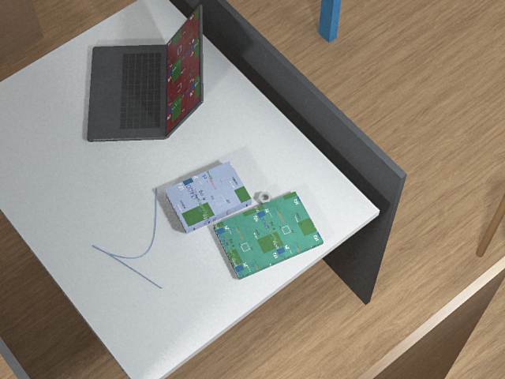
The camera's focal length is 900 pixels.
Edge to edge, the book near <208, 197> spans 14 centimeters.
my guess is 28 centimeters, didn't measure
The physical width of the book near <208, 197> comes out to 14 centimeters.
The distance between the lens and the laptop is 260 centimeters.
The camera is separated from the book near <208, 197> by 240 centimeters.
